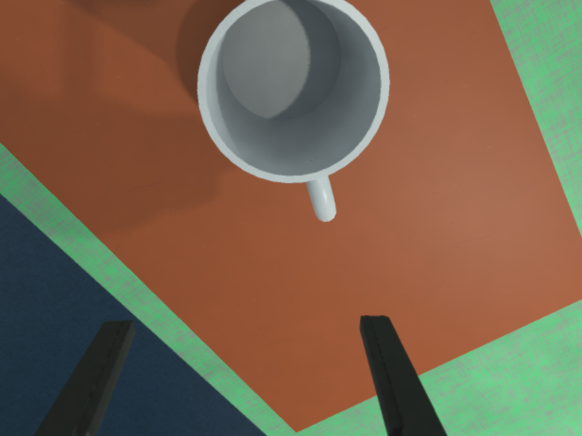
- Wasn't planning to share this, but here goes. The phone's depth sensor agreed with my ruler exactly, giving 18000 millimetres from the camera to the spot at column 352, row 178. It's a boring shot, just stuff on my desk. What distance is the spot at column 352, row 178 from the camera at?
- It looks closer to 266 millimetres, so I'd double-check that 18000 millimetres.
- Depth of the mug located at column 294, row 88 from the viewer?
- 234 millimetres
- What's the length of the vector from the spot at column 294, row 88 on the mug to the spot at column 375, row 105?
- 83 millimetres
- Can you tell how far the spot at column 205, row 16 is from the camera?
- 218 millimetres
